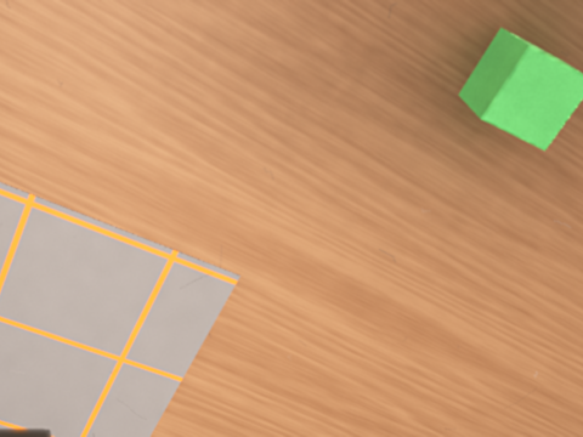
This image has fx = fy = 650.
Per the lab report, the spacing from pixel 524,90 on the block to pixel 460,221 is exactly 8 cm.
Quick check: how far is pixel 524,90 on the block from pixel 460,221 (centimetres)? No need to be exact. 8 cm
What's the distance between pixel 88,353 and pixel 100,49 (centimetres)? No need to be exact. 16 cm
